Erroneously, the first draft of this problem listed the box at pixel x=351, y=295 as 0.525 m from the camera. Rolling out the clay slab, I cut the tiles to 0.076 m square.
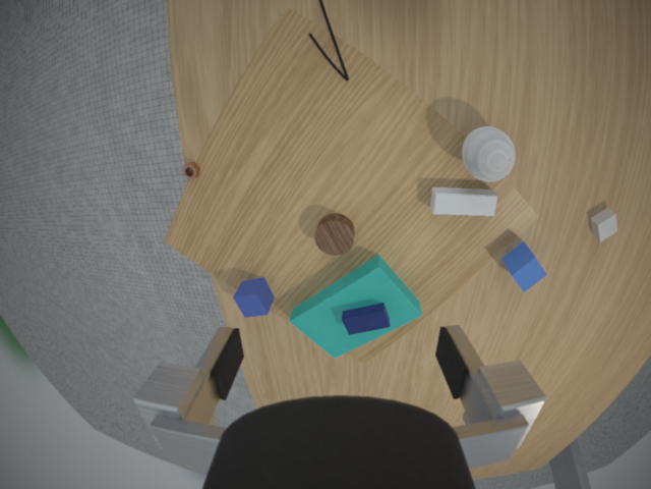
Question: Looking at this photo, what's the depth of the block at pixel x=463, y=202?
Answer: 0.314 m

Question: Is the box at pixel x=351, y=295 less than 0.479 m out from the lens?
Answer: Yes

